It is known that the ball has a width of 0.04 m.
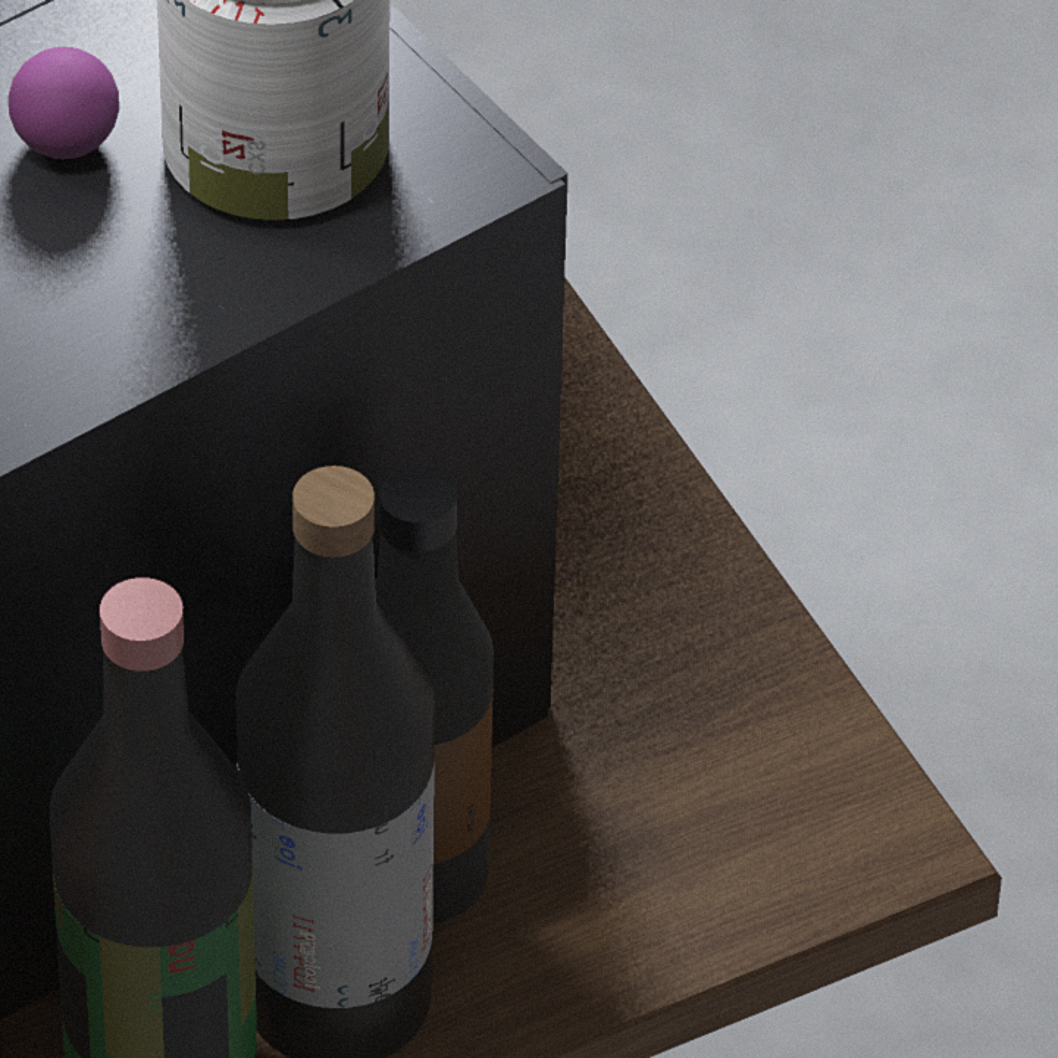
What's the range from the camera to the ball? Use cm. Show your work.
Actual size ≈ 4.0 cm (from the question)
Endpoints: (9, 102), (118, 102)
Apparent size = 118 - 9 = 109 px
Focal length ≈ 6140 px
Depth = focal length * actual size / apparent size = 6140 * 4.0 / 109 = 225.3 cm
